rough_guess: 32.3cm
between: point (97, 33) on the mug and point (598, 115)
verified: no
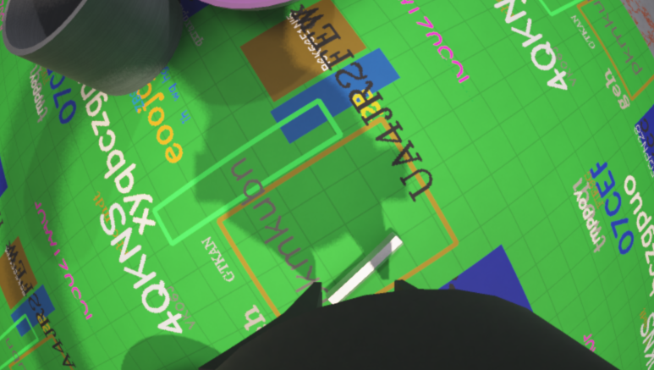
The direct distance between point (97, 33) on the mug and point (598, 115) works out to 27.8cm.
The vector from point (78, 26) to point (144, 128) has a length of 7.8cm.
